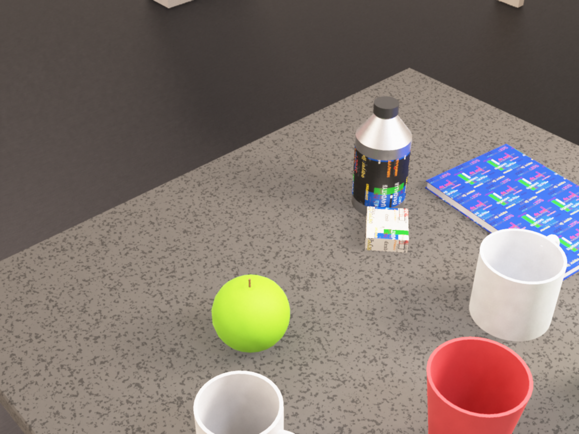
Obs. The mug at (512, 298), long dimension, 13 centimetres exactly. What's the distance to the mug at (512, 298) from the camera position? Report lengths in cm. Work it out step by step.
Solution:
Actual size: about 13.0 cm, as given
Opposite edges: (507, 340), (528, 230)
Size in the image = sqrt((528 - 507)^2 + (340 - 230)^2) = 112 px
Focal length: about 810 px
Distance from the camera = focal length * actual size / size in the image = 810 * 13.0 / 112 = 94.0 cm
